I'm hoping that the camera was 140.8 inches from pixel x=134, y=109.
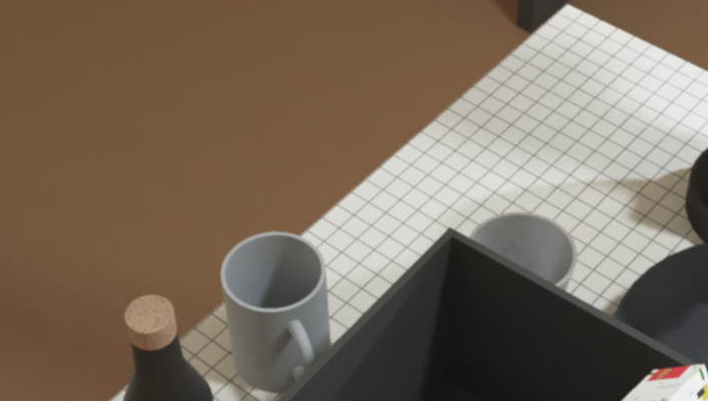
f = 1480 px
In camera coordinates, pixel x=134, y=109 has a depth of 102.7 inches.
